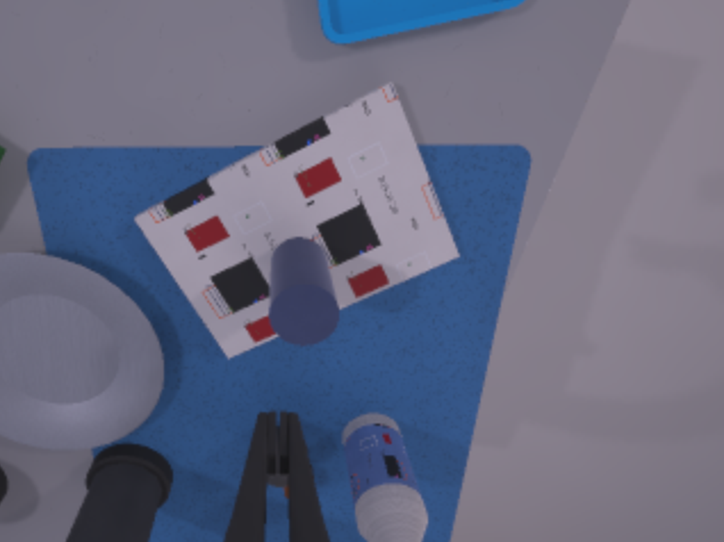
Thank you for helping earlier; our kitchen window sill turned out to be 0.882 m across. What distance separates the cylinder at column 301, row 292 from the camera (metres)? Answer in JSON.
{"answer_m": 0.301}
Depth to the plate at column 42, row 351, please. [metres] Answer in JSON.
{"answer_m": 0.39}
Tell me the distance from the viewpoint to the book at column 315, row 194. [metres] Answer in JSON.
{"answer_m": 0.365}
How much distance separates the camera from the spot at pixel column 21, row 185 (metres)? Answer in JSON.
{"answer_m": 0.33}
